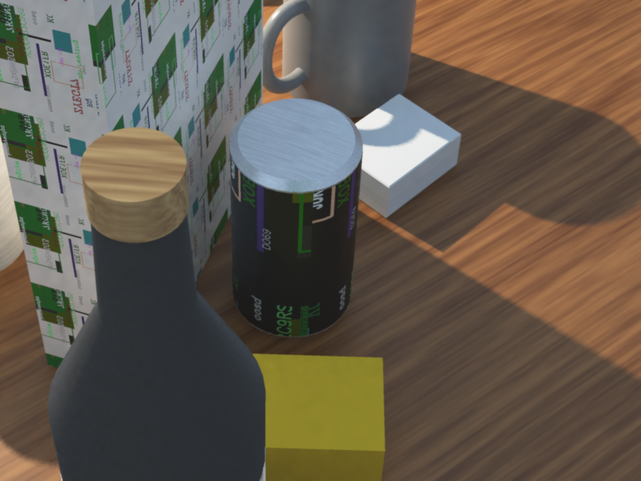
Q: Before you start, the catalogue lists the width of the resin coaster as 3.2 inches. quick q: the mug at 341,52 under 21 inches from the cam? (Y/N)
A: N
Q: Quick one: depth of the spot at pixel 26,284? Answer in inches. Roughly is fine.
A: 28 inches
